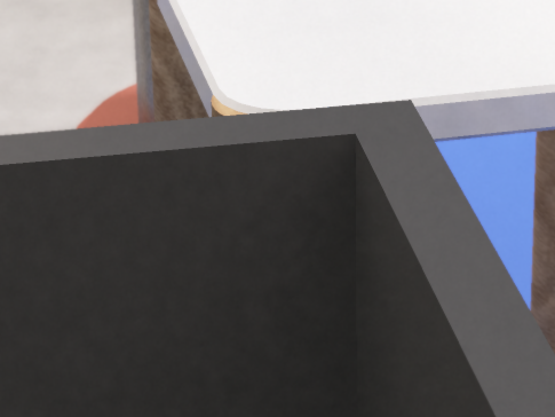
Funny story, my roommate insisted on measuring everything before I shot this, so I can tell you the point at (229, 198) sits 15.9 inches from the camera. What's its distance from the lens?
15.9 inches
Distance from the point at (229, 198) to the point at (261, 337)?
about 1.1 inches
